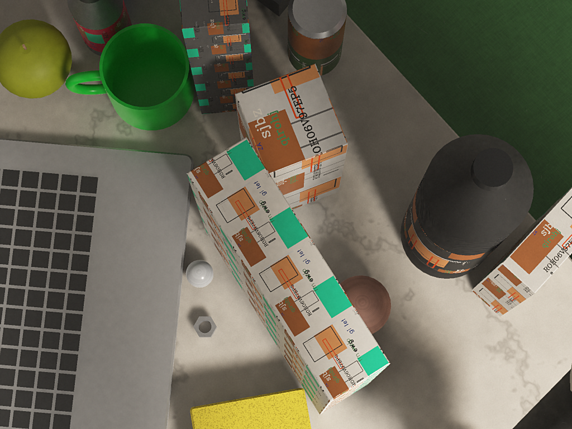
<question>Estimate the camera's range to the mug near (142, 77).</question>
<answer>138.7 cm.</answer>
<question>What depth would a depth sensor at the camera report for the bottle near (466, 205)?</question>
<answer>109.9 cm.</answer>
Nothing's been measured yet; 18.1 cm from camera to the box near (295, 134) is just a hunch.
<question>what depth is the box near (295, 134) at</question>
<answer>116.6 cm.</answer>
